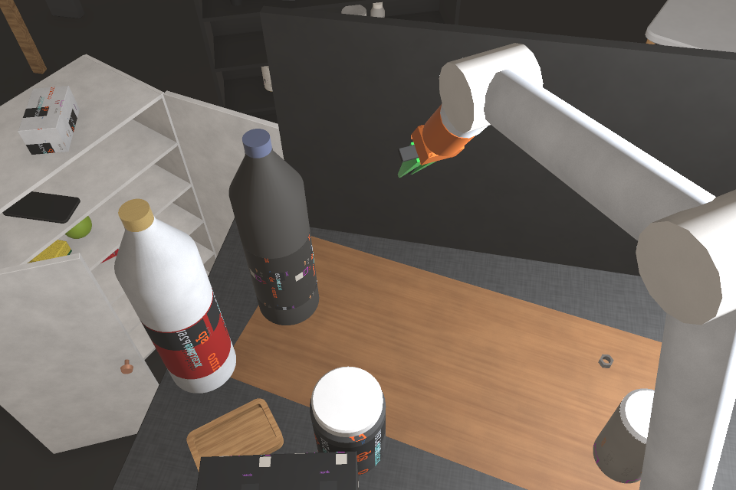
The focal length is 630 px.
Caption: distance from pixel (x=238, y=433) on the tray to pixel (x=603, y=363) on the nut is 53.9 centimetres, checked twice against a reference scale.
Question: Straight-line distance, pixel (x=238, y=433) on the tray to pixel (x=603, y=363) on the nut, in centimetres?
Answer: Measured point to point, pixel (x=238, y=433) on the tray and pixel (x=603, y=363) on the nut are 53.9 centimetres apart.

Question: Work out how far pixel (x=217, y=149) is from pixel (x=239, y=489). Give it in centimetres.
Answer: The segment joining pixel (x=217, y=149) and pixel (x=239, y=489) has a length of 112.7 centimetres.

